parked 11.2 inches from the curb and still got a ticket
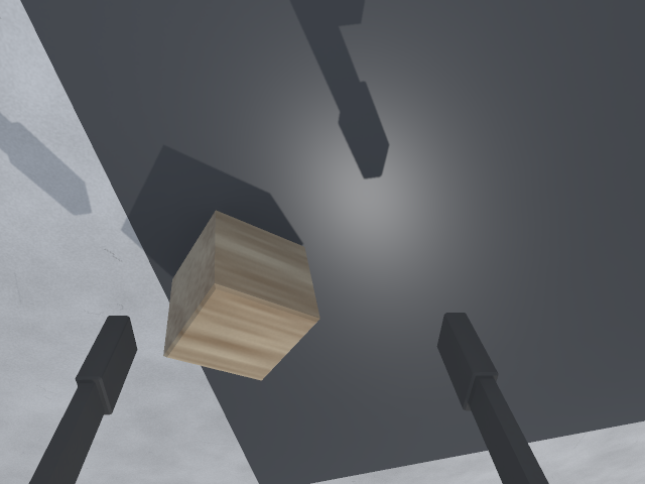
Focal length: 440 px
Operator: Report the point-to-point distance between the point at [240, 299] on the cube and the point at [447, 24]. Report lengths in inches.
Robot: 3.4 inches.
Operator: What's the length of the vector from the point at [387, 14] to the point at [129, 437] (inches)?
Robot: 8.5 inches.
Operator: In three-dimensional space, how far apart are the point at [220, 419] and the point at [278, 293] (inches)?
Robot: 4.9 inches.
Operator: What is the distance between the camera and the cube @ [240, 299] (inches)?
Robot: 4.6 inches.
